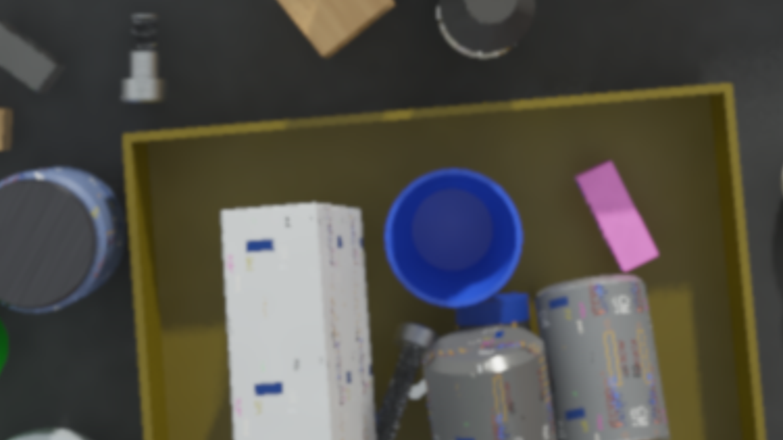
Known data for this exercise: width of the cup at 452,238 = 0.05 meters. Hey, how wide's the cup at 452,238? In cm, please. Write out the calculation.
True size ~ 5.0 cm (your figure)
There's nothing to calculate: the width is 5.0 cm.
